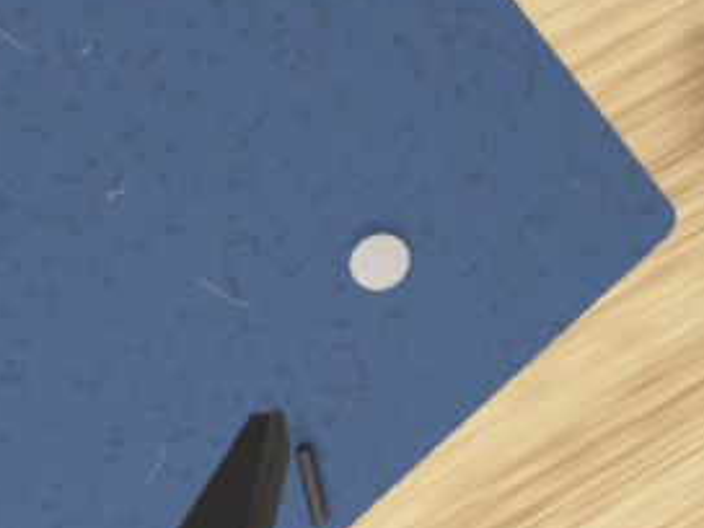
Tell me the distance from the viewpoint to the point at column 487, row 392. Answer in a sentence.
Along the camera's viewing axis, the point at column 487, row 392 is 395 mm out.

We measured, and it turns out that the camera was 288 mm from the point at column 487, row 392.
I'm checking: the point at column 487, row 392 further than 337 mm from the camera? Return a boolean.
False

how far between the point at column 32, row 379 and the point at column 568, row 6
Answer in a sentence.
A straight line from the point at column 32, row 379 to the point at column 568, row 6 would be 146 mm long.

